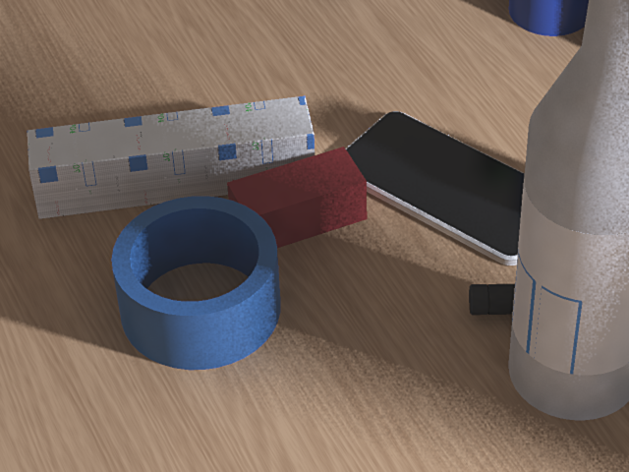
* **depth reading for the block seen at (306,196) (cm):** 103.8
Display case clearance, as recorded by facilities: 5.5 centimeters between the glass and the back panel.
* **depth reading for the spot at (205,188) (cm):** 108.1
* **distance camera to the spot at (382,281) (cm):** 103.2
